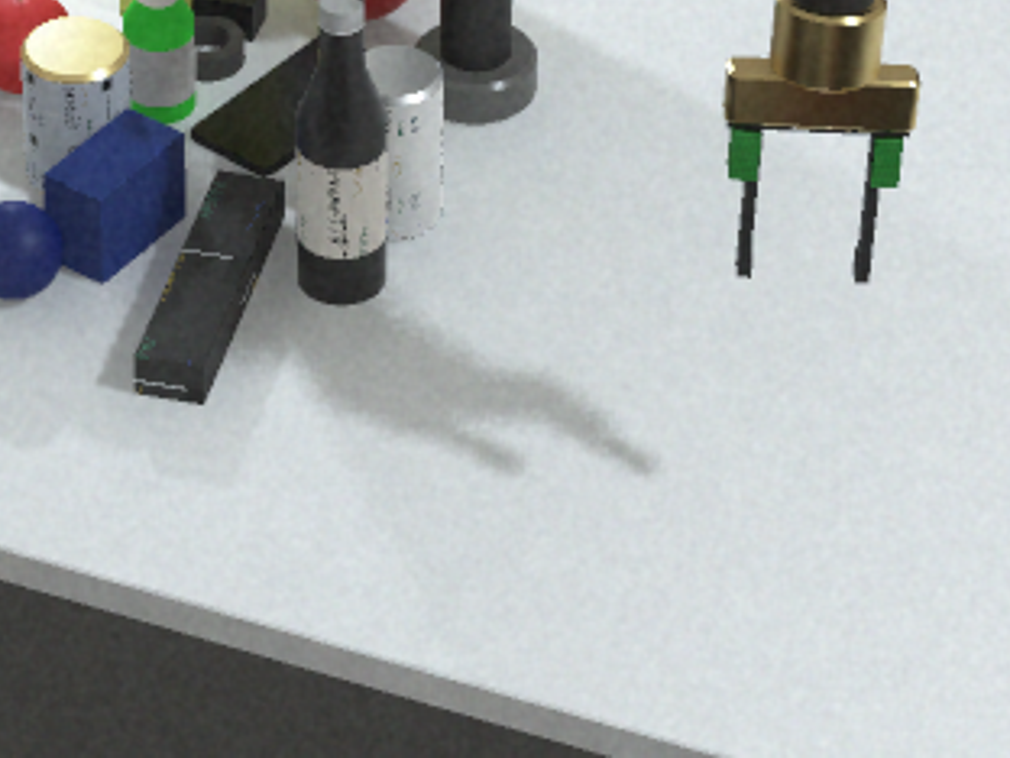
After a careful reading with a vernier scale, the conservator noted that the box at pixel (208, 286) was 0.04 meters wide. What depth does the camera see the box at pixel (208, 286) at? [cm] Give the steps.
Real size = 4.0 cm, as given
Endpoints: (173, 271), (248, 303)
Apparent size = √((248 - 173)² + (303 - 271)²) = 82 px
Focal length ≈ 5840 px
Distance = focal length · real size / apparent size = 5840 · 4.0 / 82 = 284.9 cm
